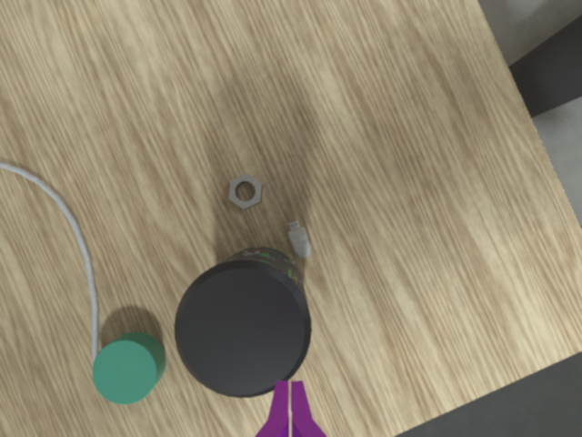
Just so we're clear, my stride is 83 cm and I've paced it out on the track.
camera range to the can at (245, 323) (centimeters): 18
